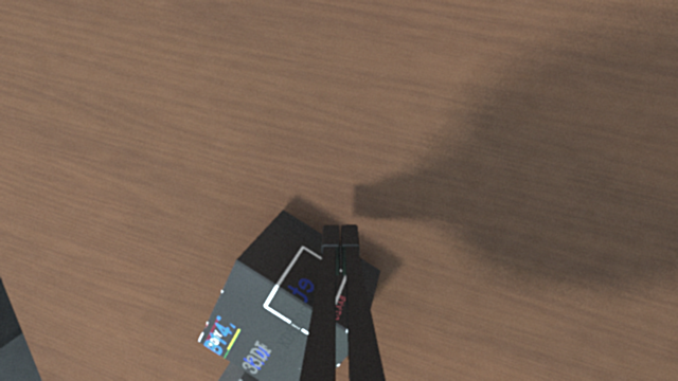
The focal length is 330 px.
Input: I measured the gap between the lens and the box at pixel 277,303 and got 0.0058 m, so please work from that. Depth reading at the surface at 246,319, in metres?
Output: 0.153 m
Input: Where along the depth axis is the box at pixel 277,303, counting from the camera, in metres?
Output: It looks closer to 0.143 m, so I'd double-check that 0.0058 m.
